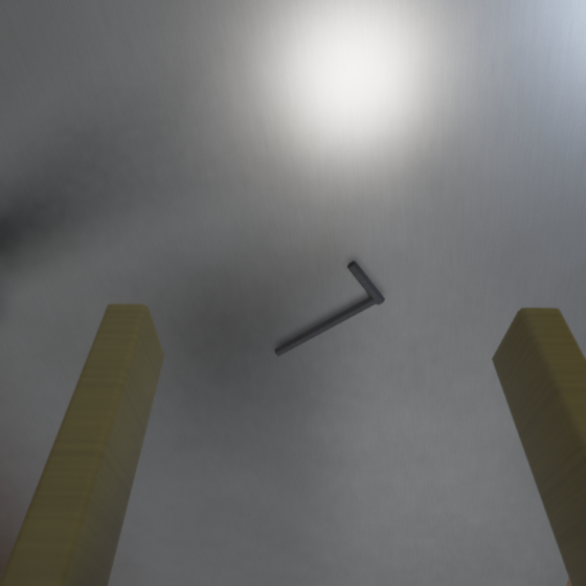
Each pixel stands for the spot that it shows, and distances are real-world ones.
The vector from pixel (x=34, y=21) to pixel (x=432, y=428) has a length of 265 millimetres.
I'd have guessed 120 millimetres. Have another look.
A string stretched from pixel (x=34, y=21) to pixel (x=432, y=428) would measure 265 millimetres.
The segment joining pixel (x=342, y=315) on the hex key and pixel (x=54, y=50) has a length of 161 millimetres.
